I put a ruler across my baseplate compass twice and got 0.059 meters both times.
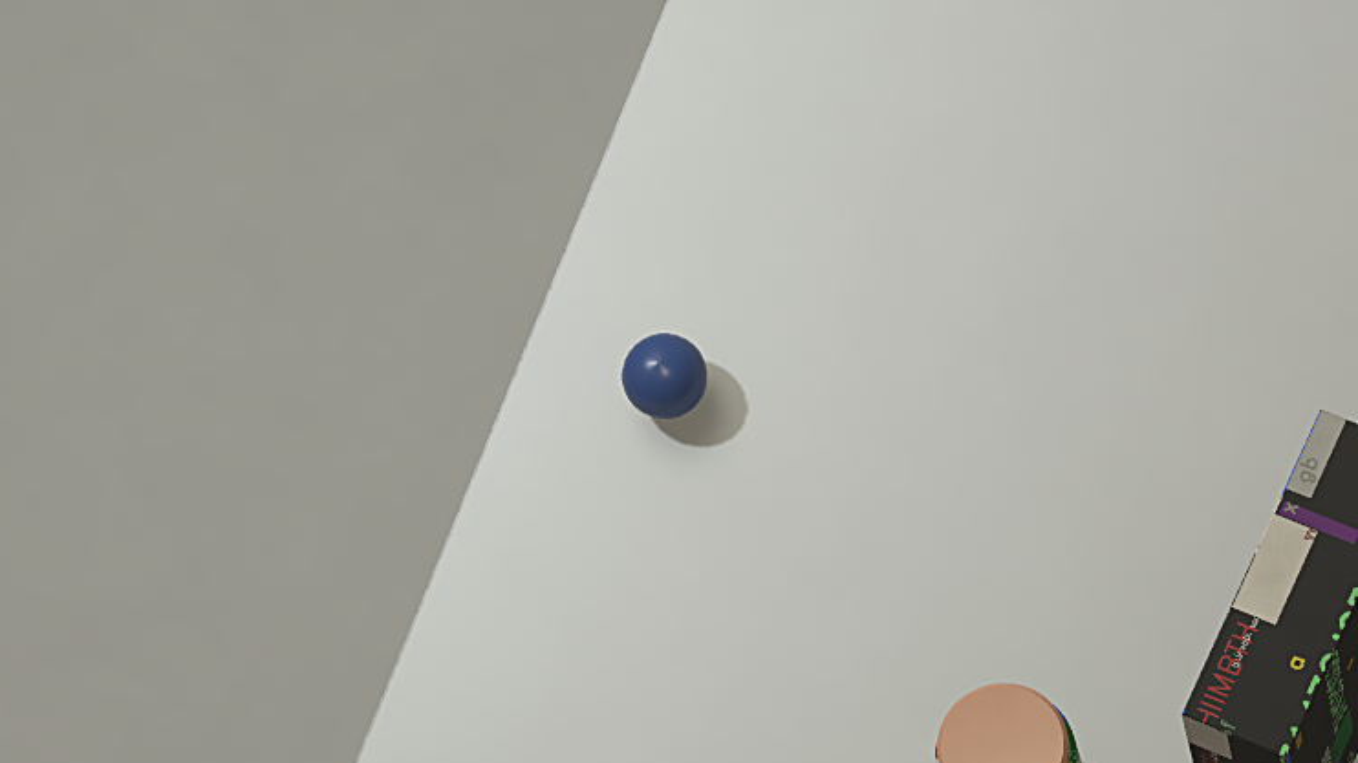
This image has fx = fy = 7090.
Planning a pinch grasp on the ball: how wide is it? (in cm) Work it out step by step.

Distance from the camera ≈ 351.1 cm
Edges: (623, 376), (707, 376)
Size in the image = 707 - 623 = 84 px
Physical size = distance from the camera * size in the image / focal length = 351.1 * 84 / 7090 = 4.2 cm
